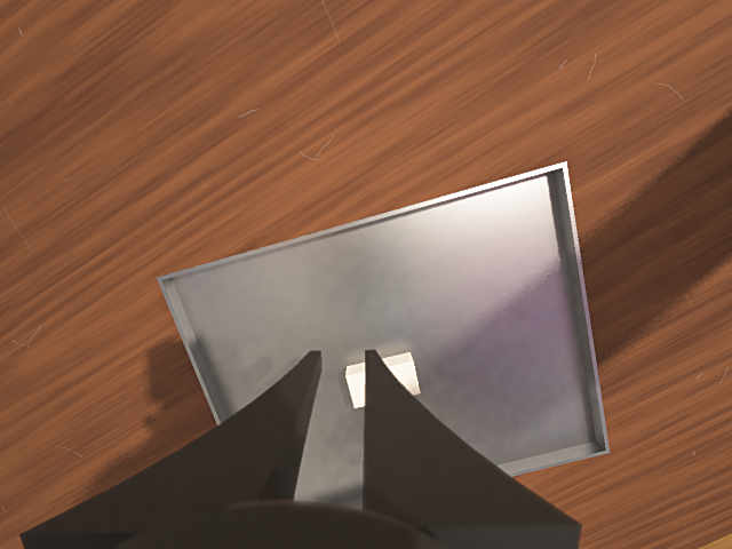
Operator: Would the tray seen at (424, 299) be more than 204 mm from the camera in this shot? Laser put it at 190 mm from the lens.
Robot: No.
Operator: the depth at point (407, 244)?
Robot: Approximately 184 mm.
